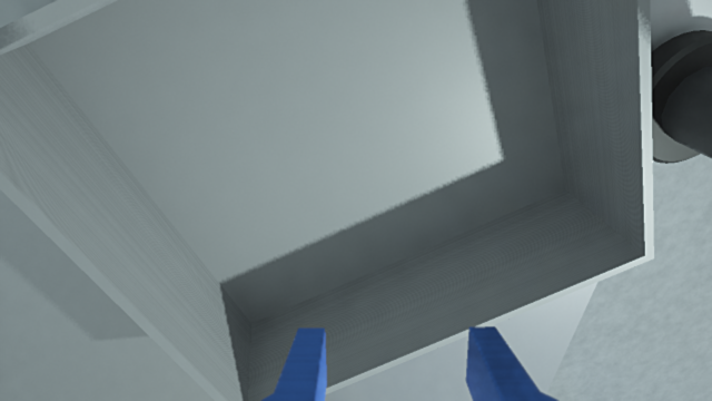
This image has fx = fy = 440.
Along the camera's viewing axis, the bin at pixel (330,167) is 29.2 cm out.
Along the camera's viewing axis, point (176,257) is 27.9 cm out.
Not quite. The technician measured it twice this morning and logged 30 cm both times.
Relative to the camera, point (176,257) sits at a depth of 30 cm.
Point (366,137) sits 30.7 cm from the camera.
